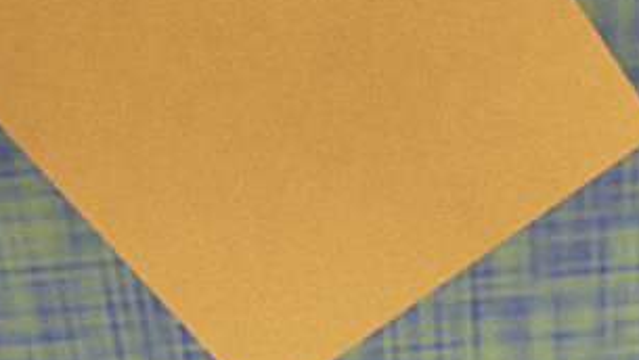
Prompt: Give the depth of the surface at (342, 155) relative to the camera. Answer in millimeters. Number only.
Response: 145

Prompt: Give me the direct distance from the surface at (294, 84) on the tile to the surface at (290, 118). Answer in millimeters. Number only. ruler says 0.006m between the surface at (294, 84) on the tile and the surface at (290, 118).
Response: 6

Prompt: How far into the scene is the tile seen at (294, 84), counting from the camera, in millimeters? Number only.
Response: 154

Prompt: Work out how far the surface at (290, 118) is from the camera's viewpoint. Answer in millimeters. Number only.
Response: 156

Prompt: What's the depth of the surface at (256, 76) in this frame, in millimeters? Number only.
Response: 154

